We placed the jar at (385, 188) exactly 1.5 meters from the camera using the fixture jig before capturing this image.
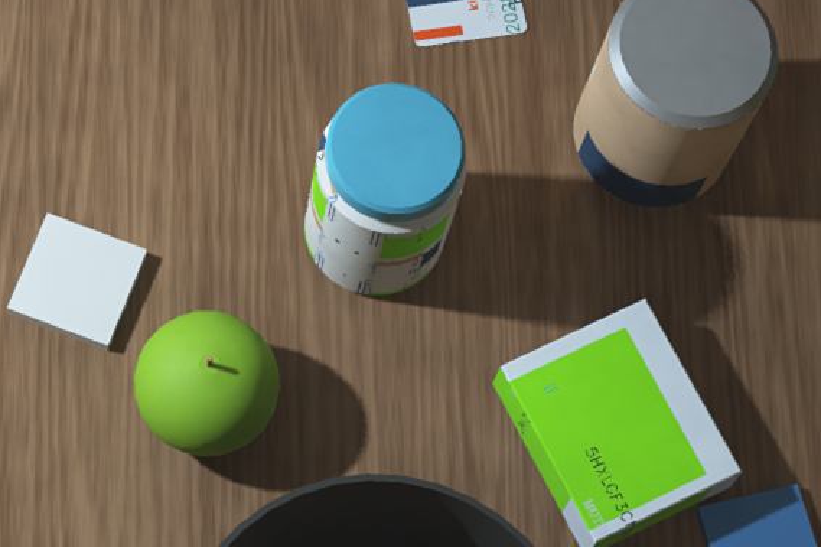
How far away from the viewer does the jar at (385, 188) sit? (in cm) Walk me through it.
Depth = 150.0 cm (given)
There's nothing to calculate: the depth is 150.0 cm.
